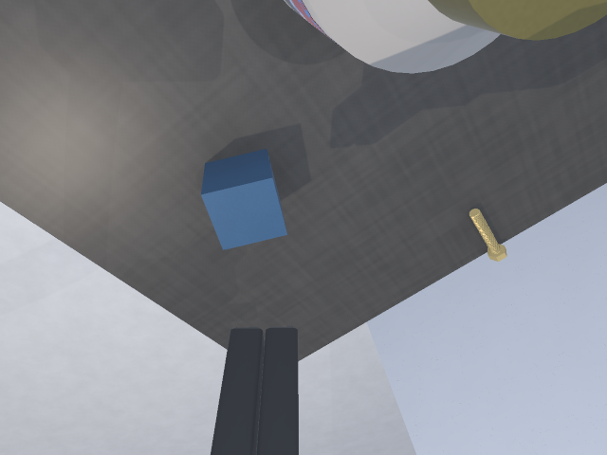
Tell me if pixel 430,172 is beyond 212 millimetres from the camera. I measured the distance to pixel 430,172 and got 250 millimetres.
yep
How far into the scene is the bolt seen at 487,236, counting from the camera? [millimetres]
279
